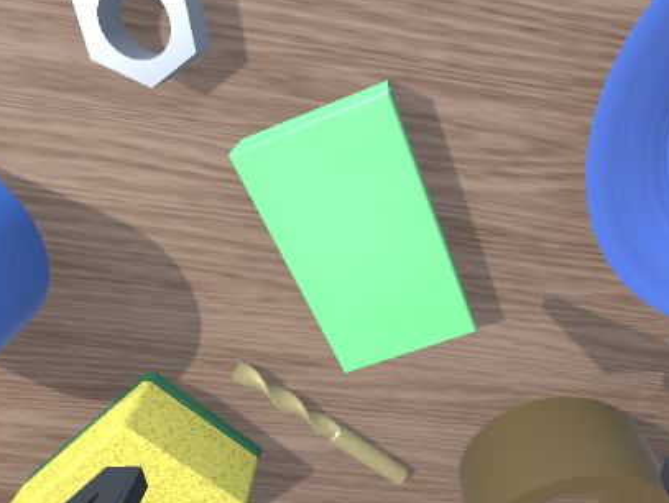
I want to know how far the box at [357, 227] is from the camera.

About 19.8 cm.

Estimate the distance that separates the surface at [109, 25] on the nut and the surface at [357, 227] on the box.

Just about 9.7 cm.

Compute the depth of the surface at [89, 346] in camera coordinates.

Depth: 25.5 cm.

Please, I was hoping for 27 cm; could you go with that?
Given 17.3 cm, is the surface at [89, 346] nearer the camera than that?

No.

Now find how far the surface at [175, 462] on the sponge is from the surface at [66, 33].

16 cm or so.

